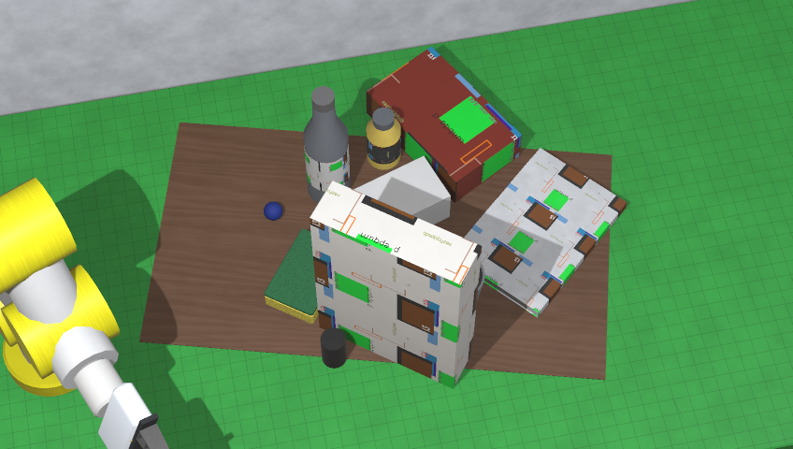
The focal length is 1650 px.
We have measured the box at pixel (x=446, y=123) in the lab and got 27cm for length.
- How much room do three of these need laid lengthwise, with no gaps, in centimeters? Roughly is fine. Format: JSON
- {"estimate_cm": 81}
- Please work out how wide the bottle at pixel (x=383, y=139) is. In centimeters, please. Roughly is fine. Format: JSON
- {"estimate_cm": 6}
